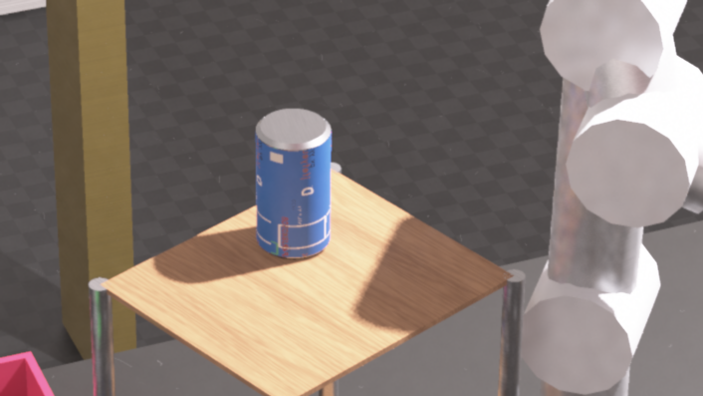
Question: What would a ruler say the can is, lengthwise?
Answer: 13 cm

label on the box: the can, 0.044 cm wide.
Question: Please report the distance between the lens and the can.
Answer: 283 cm

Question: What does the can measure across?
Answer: About 6 cm, going by the photo. Is 0.044 cm a typo?

